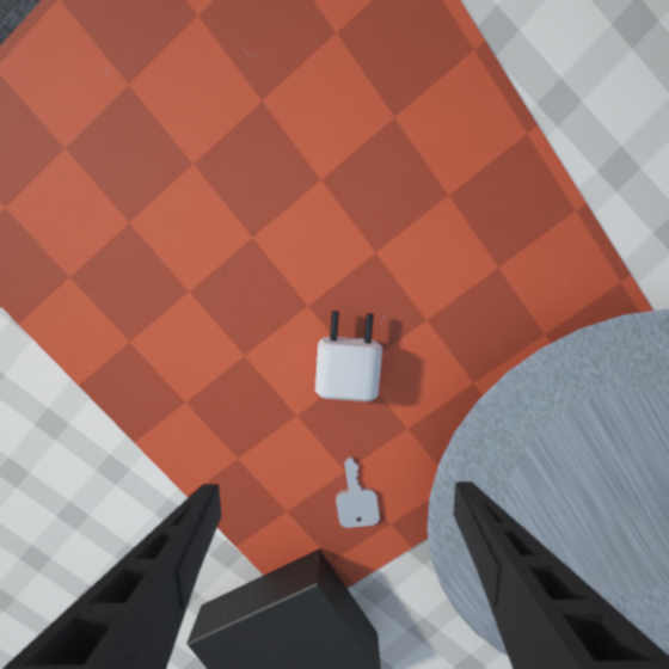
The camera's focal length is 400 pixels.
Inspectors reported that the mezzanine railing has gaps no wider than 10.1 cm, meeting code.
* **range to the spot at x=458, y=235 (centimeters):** 21.9
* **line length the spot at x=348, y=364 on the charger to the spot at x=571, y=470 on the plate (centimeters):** 15.6
